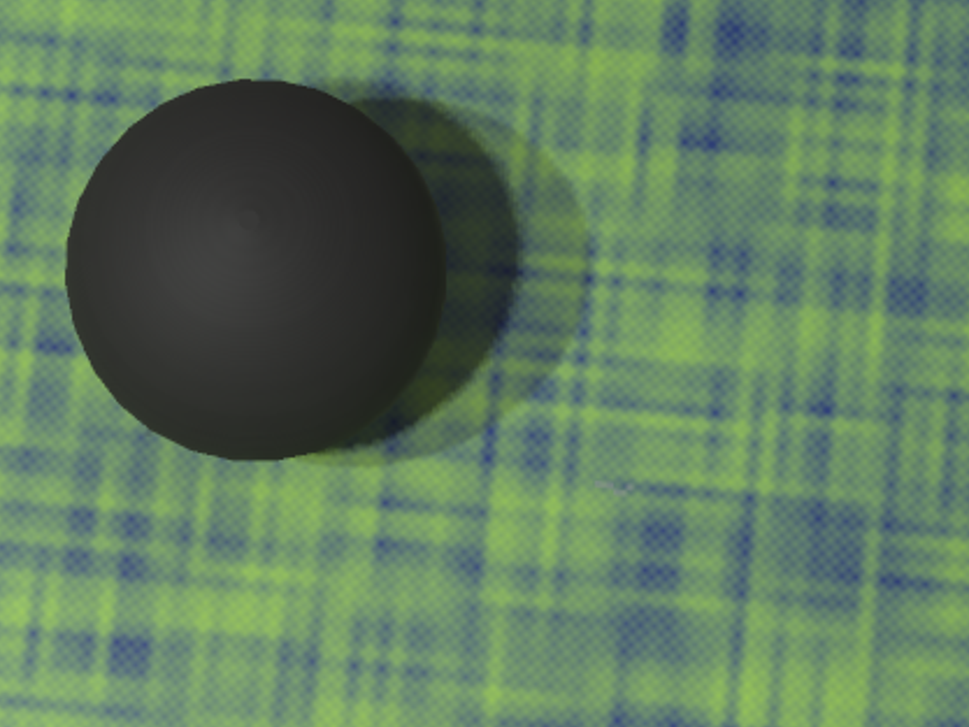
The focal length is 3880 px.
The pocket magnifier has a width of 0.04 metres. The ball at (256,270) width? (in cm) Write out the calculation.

Depth ≈ 37.7 cm
Edge pixels: (66, 270), (444, 270)
Size in the image = 444 − 66 = 378 px
Actual size = depth × size in the image ÷ focal length = 37.7 × 378 ÷ 3880 = 3.7 cm
